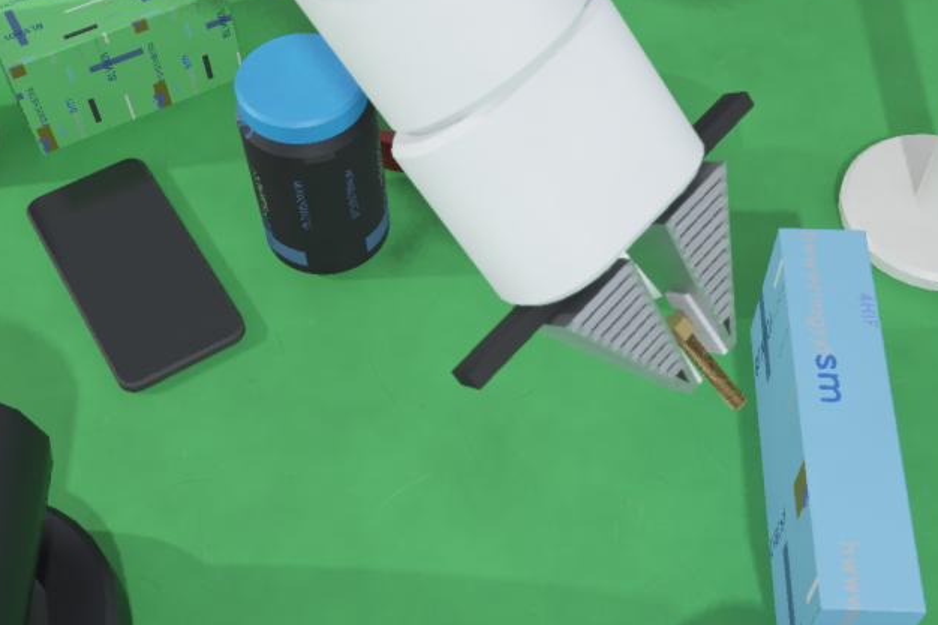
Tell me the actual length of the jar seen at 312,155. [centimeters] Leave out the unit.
12.9
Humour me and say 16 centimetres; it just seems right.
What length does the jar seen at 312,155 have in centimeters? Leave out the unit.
12.9
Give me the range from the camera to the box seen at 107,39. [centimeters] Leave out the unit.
70.6
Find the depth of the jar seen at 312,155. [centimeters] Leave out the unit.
60.8
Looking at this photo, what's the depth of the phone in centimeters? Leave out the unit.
68.3
